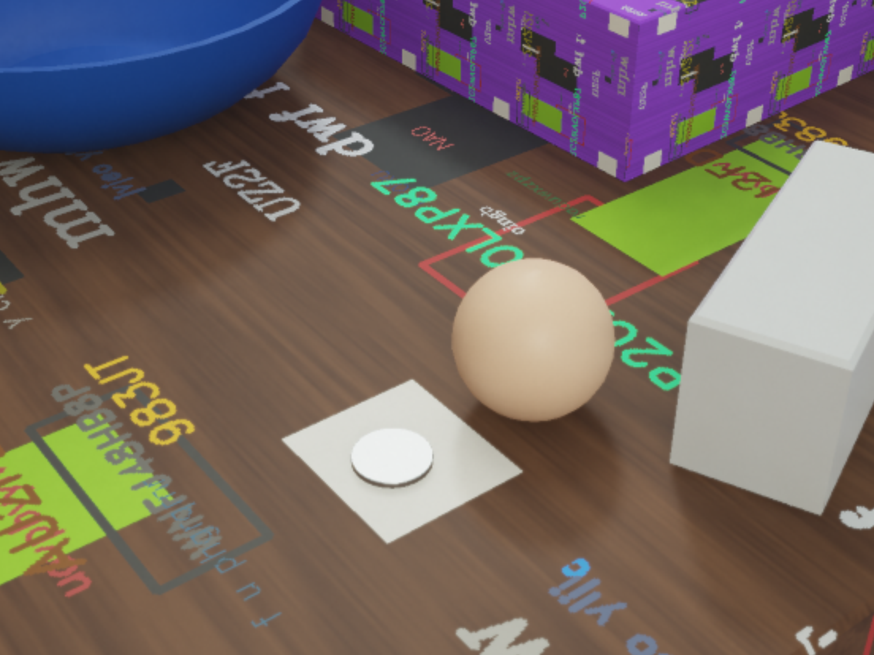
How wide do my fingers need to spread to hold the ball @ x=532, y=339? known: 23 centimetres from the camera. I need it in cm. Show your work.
Depth = 23.0 cm (as stated)
Edge pixels: (453, 339), (613, 339)
Span in pixels = 613 - 453 = 160 px
Focal length ≈ 1370 px
Real span = depth * span in pixels / focal length = 23.0 * 160 / 1370 = 2.7 cm
